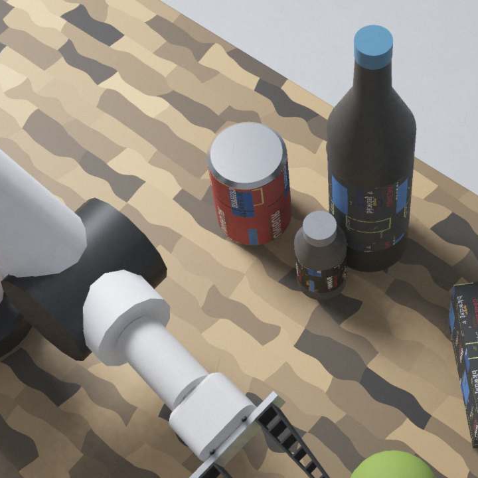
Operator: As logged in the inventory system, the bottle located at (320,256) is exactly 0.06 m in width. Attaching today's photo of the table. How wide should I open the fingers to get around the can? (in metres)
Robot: 0.093 m wide.
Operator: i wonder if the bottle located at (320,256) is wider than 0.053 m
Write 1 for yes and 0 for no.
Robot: 1
